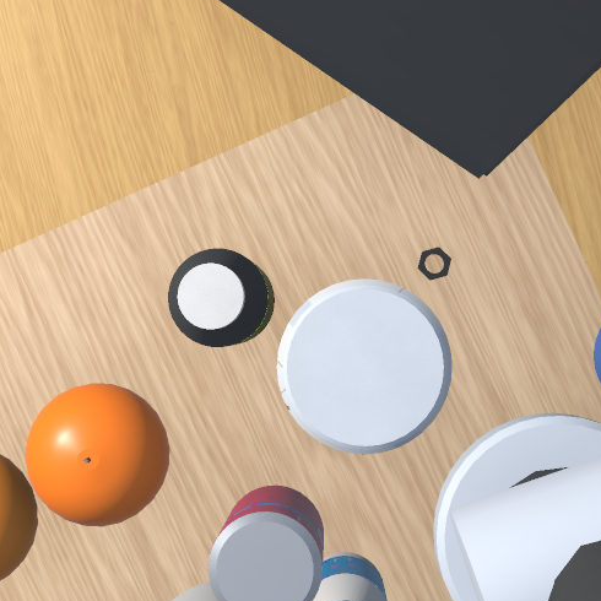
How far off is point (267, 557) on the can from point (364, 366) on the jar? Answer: 104 millimeters.
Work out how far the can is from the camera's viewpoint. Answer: 769 millimeters.
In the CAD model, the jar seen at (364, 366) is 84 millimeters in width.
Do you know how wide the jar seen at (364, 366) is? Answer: 84 millimeters.
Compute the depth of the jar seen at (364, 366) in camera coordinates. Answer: 804 millimeters.
